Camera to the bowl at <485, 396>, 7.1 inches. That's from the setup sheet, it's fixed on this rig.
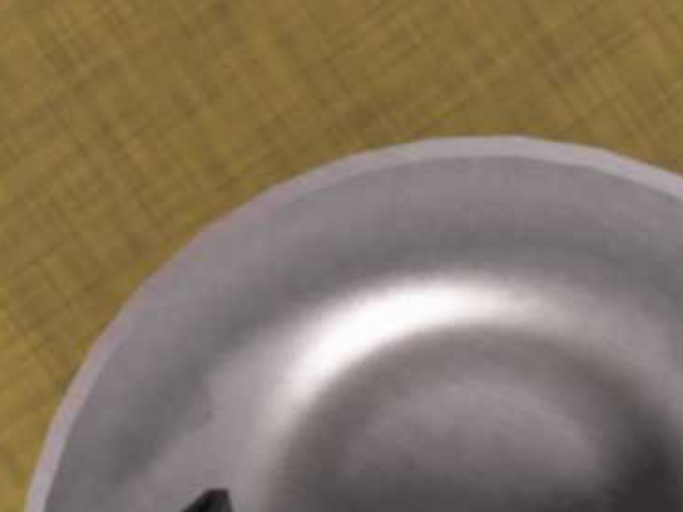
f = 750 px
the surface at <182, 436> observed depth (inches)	6.7
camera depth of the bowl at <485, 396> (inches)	7.1
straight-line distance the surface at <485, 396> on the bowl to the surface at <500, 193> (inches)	2.2
